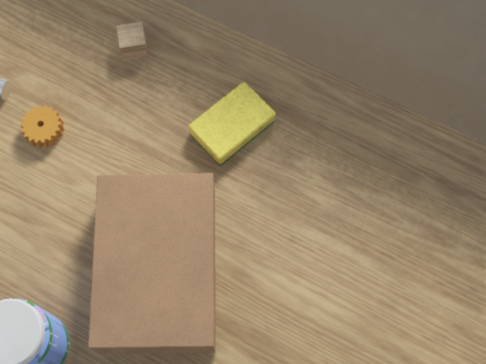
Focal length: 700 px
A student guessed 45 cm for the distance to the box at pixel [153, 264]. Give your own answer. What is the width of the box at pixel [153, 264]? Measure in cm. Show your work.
Depth: about 80.9 cm
Edge pixels: (93, 263), (215, 263)
Span in pixels = 215 - 93 = 122 px
Real span = depth * span in pixels / focal length = 80.9 * 122 / 700 = 14.1 cm
